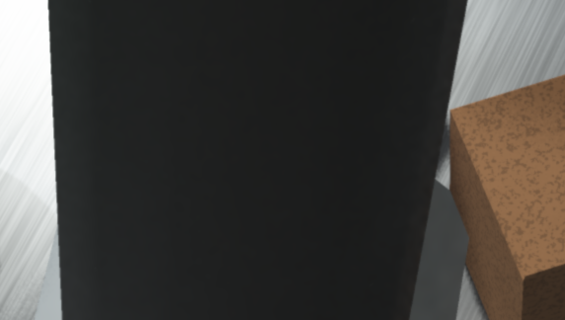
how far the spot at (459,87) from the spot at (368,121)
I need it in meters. 0.38 metres.
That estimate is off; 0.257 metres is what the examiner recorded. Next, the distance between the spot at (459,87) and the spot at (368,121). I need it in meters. 0.257 metres.
